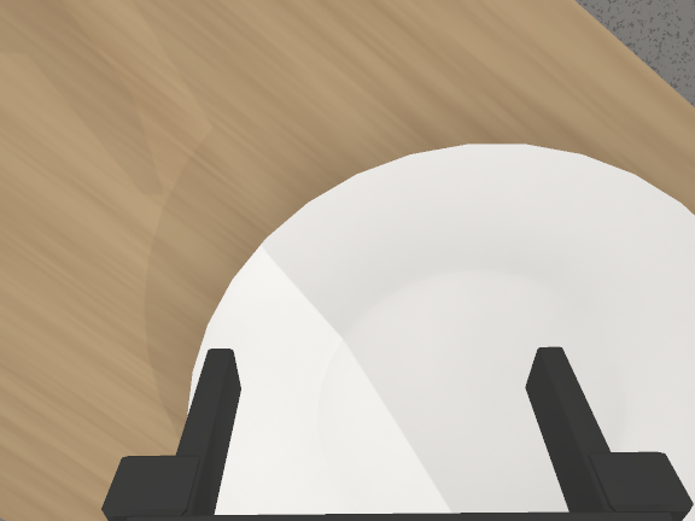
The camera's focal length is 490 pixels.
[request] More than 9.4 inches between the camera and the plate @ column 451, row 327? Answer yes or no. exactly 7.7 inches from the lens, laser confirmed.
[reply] No.
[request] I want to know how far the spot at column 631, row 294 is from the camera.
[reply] 7.2 inches.
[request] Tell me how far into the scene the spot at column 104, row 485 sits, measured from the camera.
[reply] 8.7 inches.
